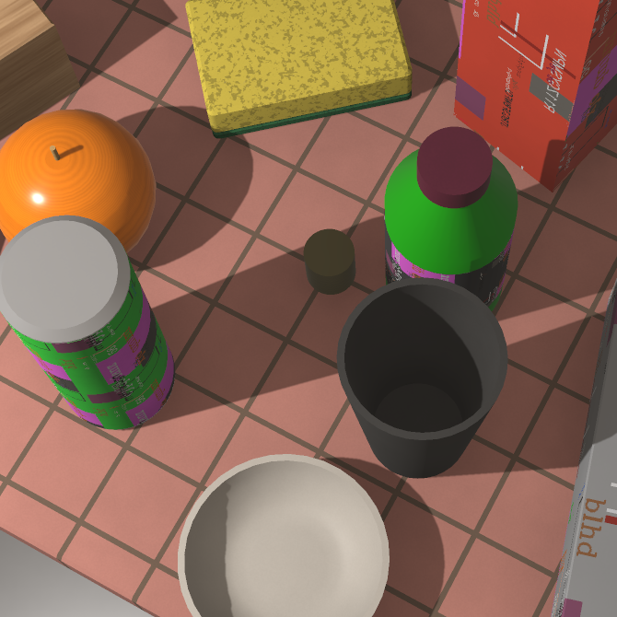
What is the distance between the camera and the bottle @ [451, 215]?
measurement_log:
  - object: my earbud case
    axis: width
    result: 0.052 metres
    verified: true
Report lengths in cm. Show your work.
Real size ≈ 5.5 cm
Edge pixels: (385, 201), (514, 226)
Size in the image = √((514 - 385)² + (226 - 201)²) = 131 px
Focal length ≈ 1470 px
Depth = focal length × real size / size in the image = 1470 × 5.5 / 131 = 61.7 cm
